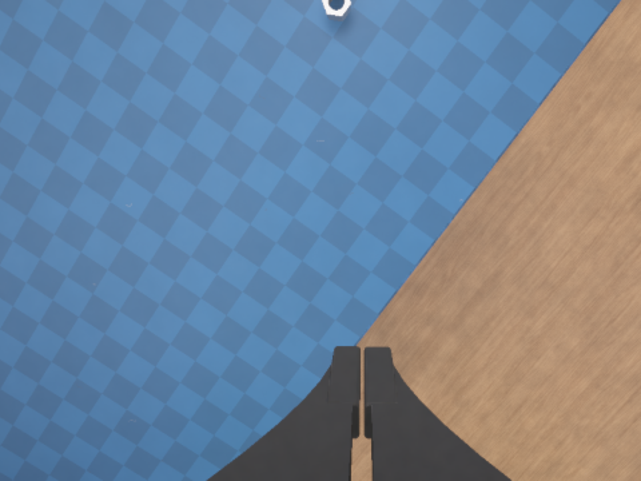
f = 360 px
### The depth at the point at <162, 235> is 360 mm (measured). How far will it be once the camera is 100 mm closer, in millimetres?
That would be 260 mm.

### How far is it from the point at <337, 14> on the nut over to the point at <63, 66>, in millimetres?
247 mm

